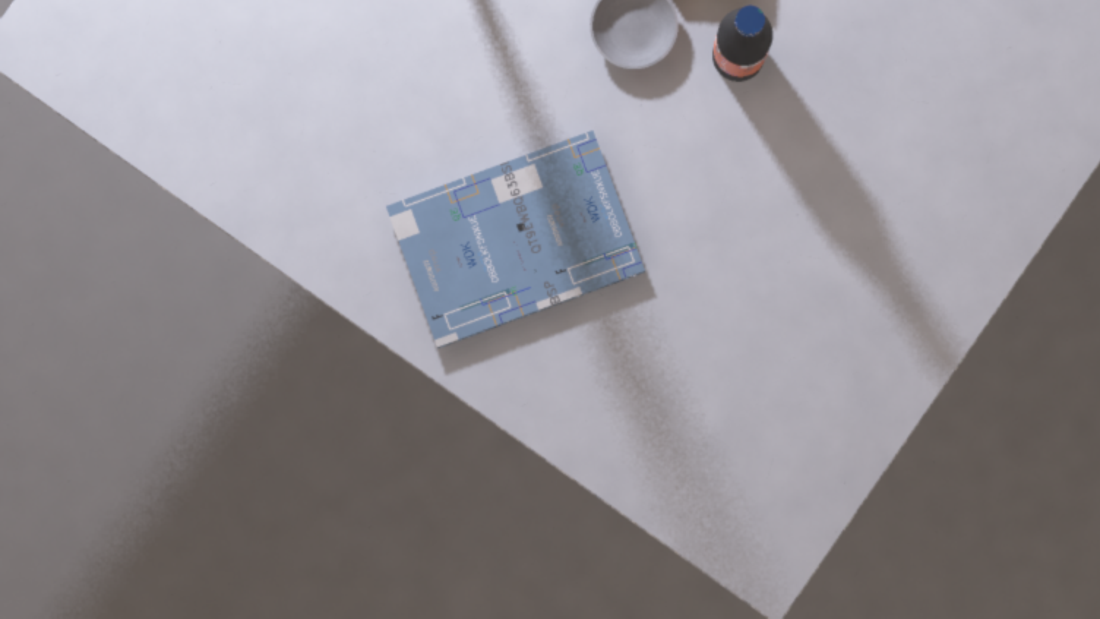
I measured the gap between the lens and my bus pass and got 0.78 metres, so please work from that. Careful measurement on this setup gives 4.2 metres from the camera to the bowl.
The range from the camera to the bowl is 4.2 metres.
